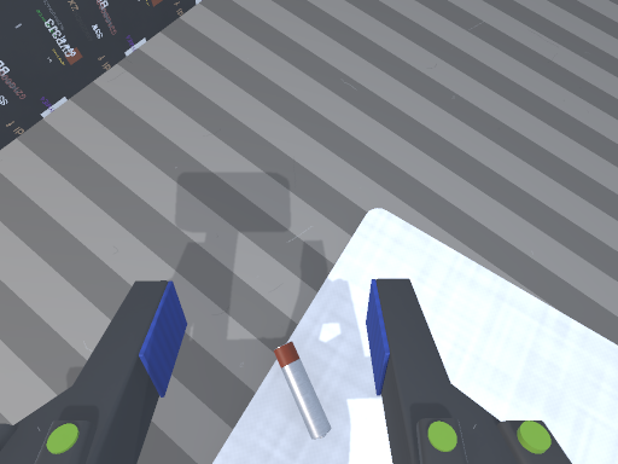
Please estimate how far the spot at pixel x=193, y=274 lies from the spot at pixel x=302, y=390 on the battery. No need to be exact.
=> I get 8 cm.
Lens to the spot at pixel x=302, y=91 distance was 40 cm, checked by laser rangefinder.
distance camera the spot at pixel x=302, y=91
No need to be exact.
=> 40 cm from the camera.
